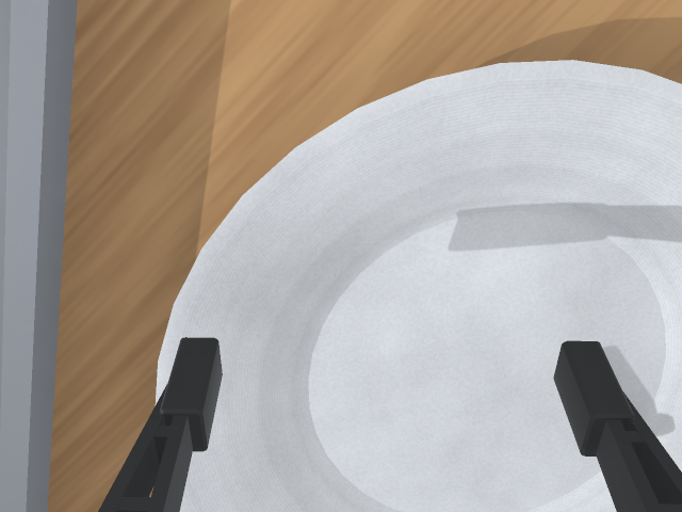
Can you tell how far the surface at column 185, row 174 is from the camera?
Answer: Roughly 16.3 centimetres.
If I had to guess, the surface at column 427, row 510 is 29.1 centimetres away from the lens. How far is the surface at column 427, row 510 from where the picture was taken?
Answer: The depth is 20.5 centimetres.
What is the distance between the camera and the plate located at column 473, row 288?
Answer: Its depth is about 17.8 centimetres.
